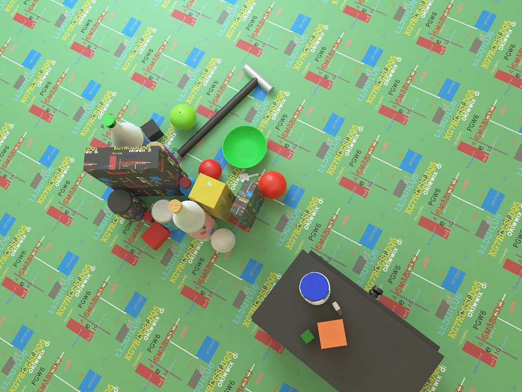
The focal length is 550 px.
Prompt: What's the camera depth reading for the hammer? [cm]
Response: 161.7

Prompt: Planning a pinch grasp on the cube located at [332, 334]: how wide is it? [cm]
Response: 5.2

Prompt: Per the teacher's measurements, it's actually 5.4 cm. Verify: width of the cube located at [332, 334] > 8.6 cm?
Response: No

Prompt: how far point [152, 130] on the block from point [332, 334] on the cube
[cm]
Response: 84.4

